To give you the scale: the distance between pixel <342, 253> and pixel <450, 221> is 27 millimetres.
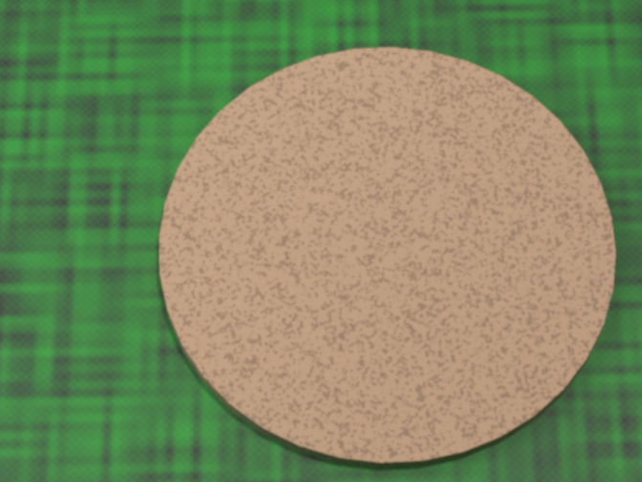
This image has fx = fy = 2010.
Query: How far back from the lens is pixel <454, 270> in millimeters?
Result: 472 millimetres.
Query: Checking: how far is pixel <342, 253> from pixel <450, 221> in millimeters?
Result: 27 millimetres.
